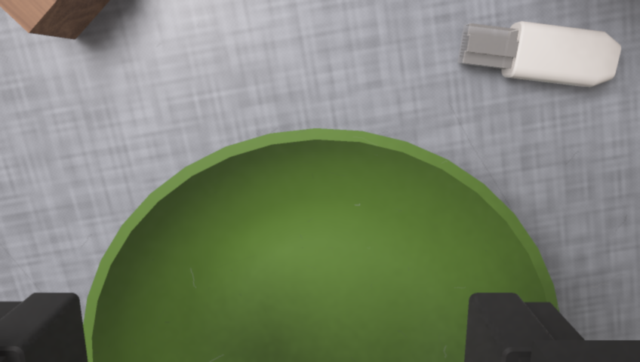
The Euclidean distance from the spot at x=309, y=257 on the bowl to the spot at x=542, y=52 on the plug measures 3.8 inches.
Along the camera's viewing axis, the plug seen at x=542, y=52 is 5.8 inches out.
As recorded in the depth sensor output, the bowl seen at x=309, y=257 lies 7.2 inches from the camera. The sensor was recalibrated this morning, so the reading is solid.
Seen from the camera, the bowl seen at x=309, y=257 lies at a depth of 7.2 inches.
